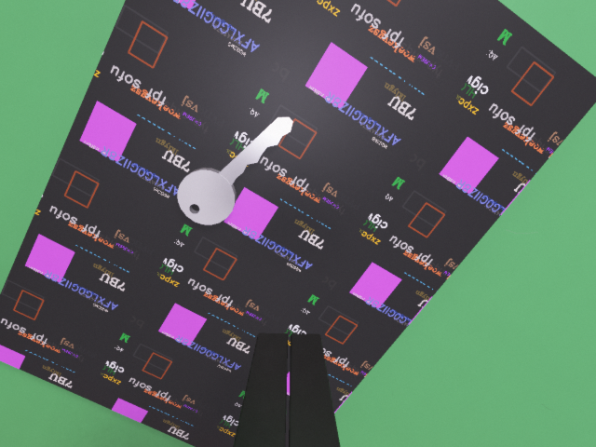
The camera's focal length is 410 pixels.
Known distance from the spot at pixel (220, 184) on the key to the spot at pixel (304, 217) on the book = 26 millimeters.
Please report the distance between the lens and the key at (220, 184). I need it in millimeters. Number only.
115

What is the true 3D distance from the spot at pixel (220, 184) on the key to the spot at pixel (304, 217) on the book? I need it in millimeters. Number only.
26

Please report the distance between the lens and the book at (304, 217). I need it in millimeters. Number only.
122

